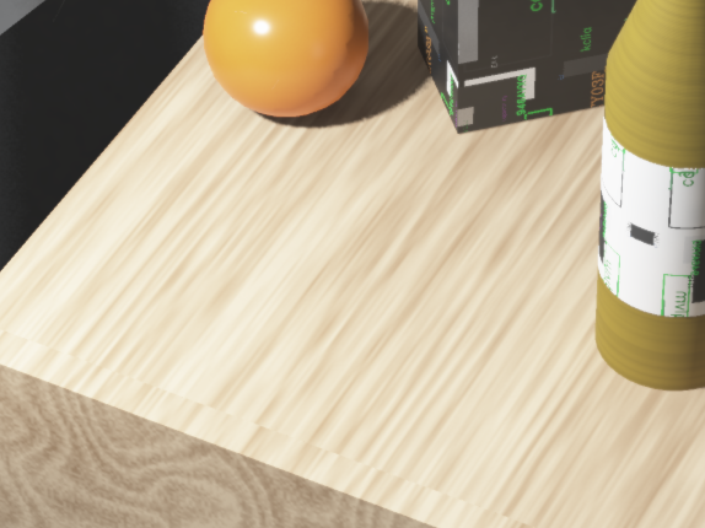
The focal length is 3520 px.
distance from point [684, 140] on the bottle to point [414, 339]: 0.16 m
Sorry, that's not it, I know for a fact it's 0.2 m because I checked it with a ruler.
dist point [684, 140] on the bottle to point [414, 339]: 0.2 m
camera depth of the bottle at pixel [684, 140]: 1.55 m
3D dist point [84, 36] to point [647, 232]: 1.23 m
